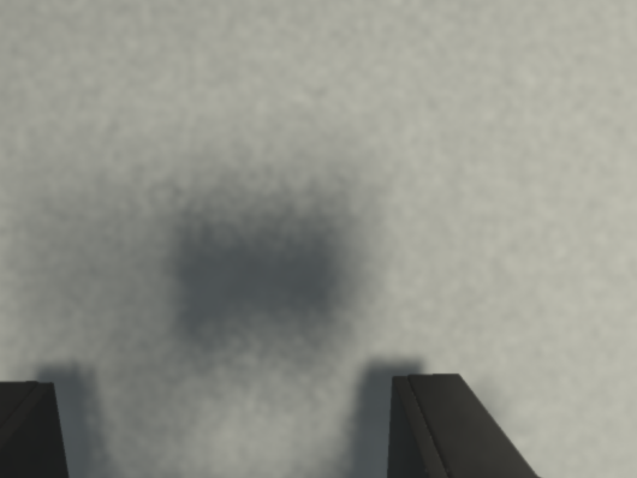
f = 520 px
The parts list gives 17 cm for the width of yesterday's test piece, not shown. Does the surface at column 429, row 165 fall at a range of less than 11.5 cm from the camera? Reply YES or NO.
YES
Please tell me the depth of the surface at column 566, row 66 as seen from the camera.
8.2 cm
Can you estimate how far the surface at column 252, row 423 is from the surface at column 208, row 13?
7 cm
